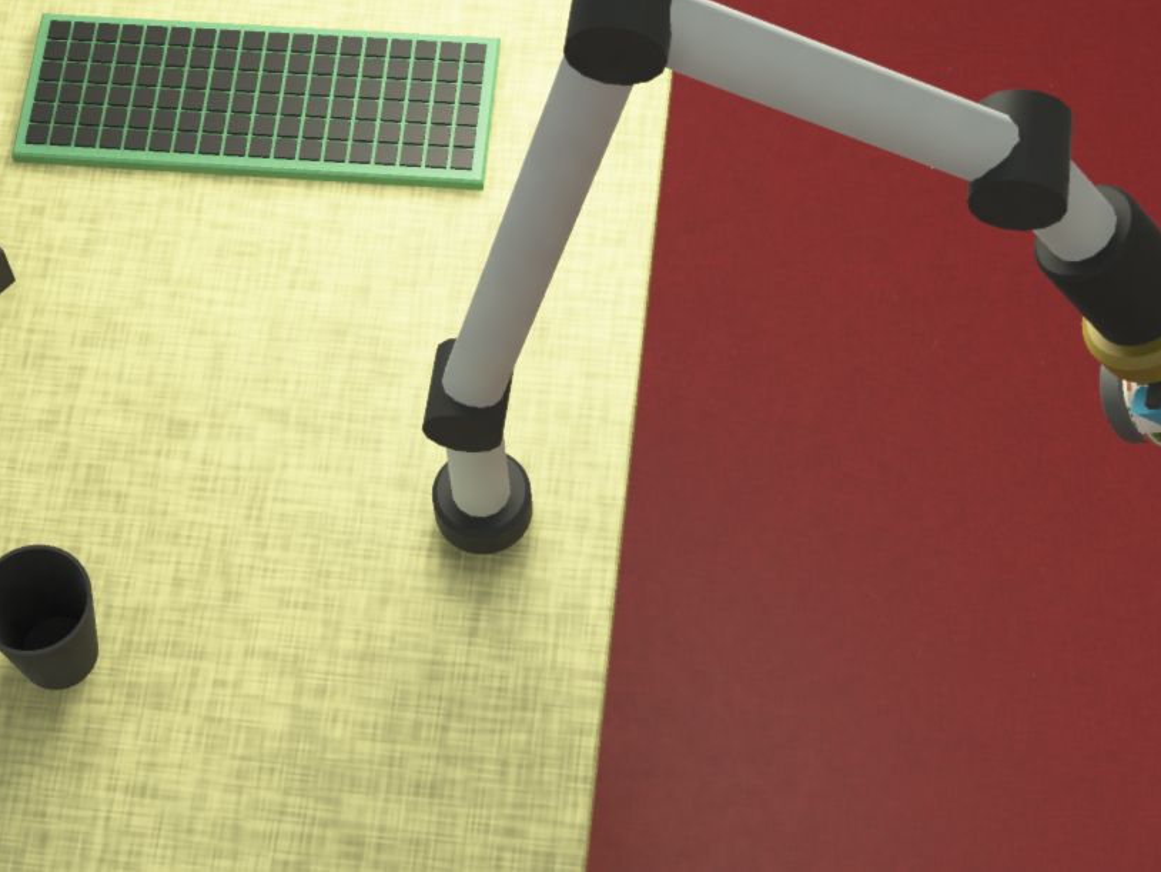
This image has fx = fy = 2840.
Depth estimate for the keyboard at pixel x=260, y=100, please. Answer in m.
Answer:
approximately 2.14 m
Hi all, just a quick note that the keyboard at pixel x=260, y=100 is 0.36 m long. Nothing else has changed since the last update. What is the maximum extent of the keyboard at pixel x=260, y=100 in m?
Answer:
0.36 m
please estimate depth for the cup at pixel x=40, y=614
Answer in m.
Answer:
approximately 1.95 m
